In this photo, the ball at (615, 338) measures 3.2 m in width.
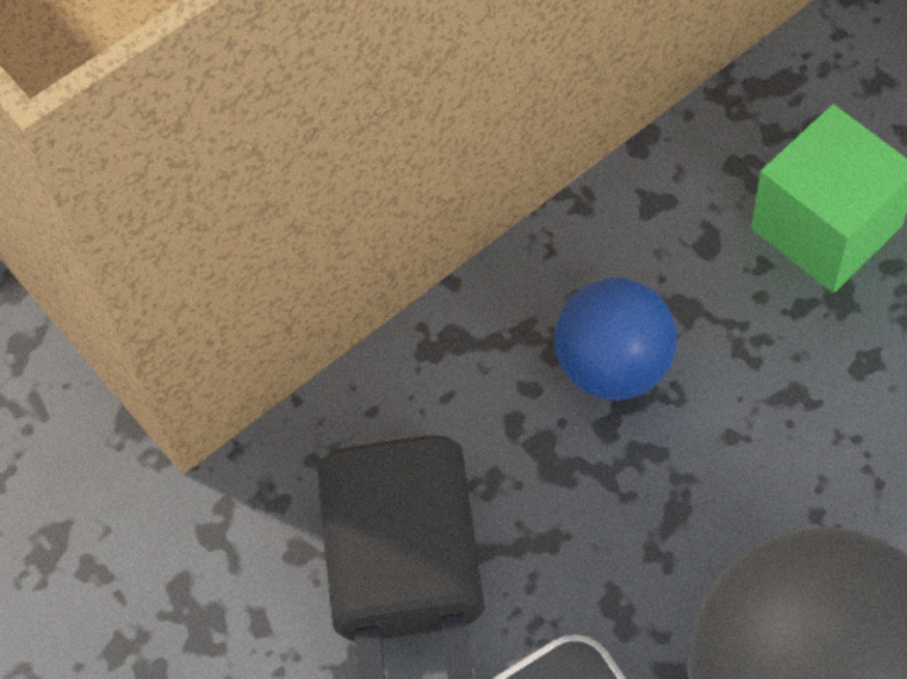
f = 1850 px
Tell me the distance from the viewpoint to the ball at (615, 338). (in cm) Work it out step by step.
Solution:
3.2 m can't be right, so I'll go by the picture.
Actual span ~ 3.2 cm
Opposite edges: (556, 339), (675, 339)
Span in pixels = 675 - 556 = 119 px
Distance = focal length * actual span / span in pixels = 1850 * 3.2 / 119 = 49.7 cm
